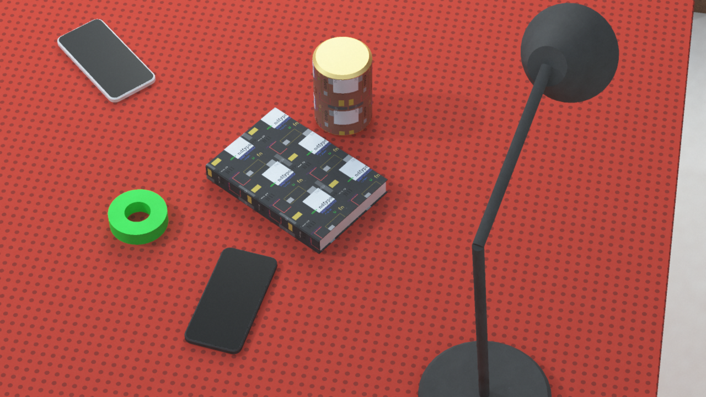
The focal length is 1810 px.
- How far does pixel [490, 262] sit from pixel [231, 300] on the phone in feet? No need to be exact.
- About 1 ft.
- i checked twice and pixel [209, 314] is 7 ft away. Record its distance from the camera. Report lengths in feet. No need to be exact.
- 7 ft.
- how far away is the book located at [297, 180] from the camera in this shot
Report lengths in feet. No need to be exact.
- About 7 ft.
